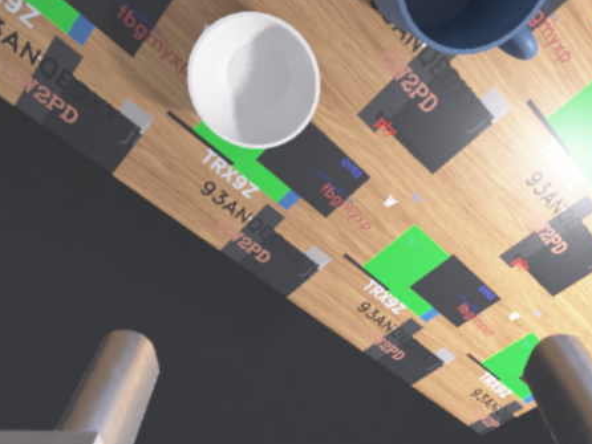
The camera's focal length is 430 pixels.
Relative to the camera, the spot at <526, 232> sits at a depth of 43.5 cm.
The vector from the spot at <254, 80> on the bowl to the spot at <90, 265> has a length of 116.7 cm.
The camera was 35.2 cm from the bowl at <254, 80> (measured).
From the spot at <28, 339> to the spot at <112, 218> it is 62.1 cm.
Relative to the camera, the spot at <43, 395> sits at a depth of 161.1 cm.
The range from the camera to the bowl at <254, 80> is 35.2 cm.
